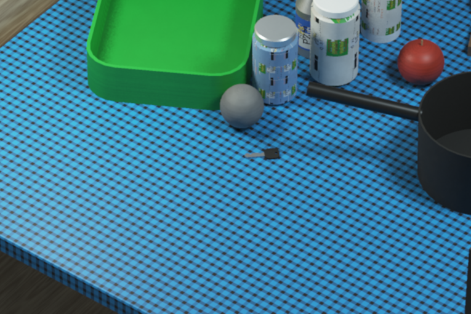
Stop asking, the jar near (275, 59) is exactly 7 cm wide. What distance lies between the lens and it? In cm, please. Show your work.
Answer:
Physical size: about 7.0 cm (given)
Opposite edges: (253, 59), (297, 60)
Apparent size = sqrt((297 - 253)^2 + (60 - 59)^2) = 44 px
Focal length: about 3170 px
Distance = focal length * physical size / apparent size = 3170 * 7.0 / 44 = 504.3 cm
